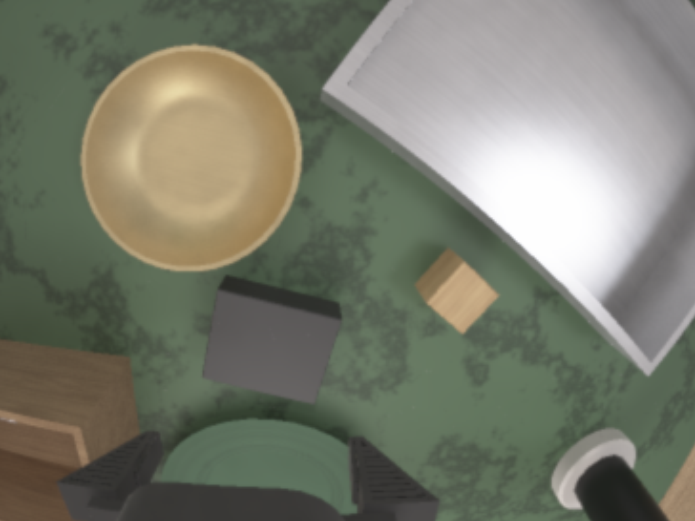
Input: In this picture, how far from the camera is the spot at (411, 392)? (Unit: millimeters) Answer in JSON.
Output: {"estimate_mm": 302}
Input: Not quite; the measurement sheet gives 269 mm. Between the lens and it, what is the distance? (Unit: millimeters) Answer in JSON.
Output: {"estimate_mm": 269}
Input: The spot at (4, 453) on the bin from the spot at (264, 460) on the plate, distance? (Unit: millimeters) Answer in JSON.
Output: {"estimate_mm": 232}
